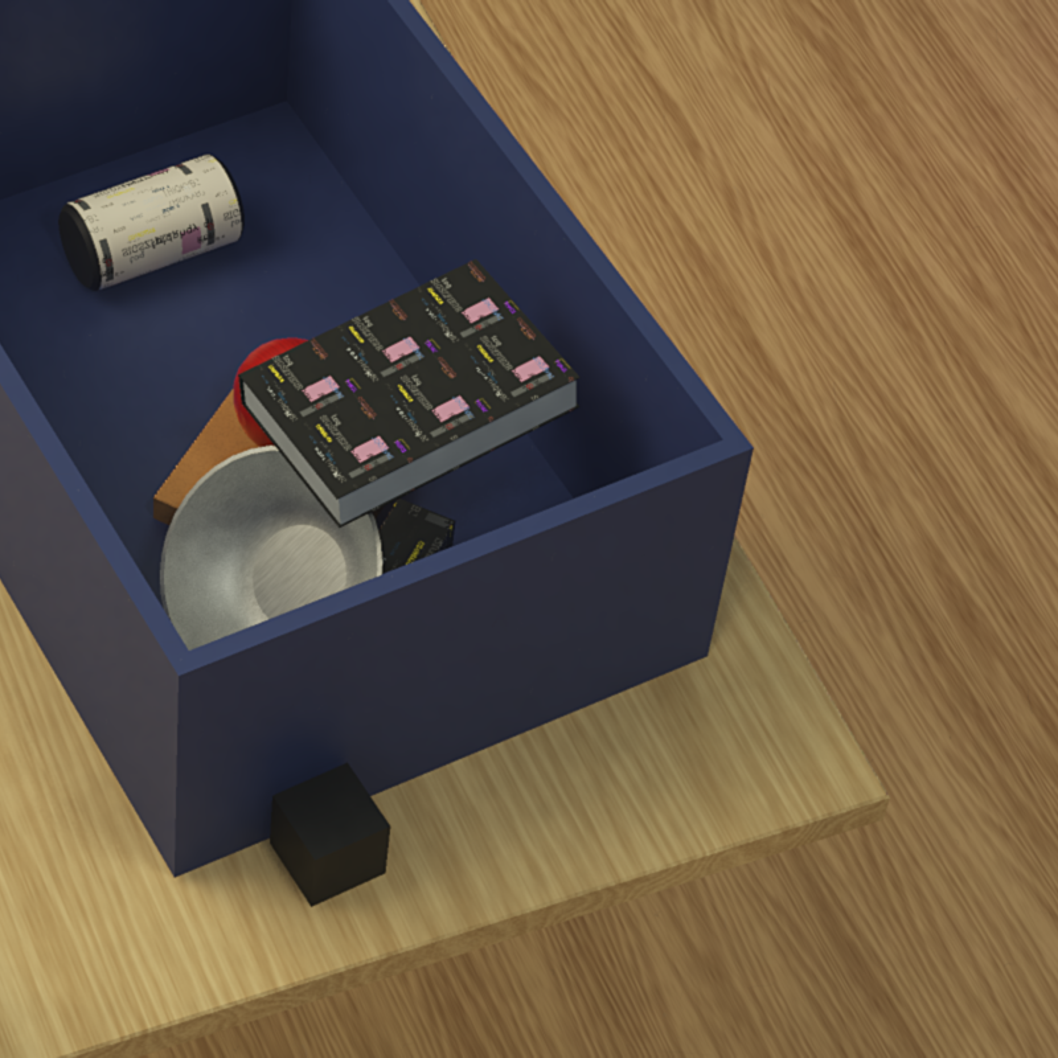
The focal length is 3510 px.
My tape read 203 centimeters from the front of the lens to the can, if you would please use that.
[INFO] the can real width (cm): 5
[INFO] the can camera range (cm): 203
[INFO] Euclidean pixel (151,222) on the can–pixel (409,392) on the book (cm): 27
